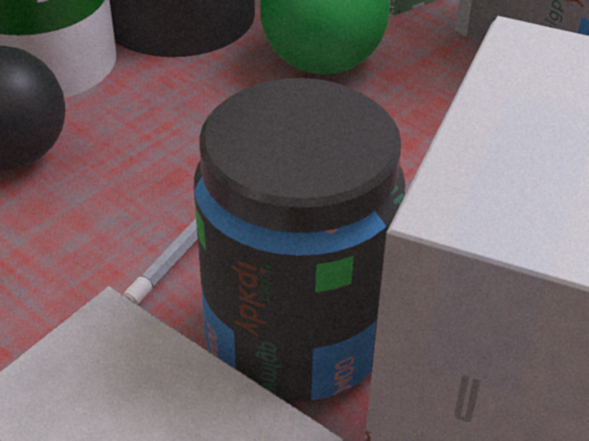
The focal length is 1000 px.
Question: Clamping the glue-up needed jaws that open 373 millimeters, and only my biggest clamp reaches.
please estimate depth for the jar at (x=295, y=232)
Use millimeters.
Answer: 314

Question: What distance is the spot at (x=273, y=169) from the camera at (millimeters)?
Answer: 316

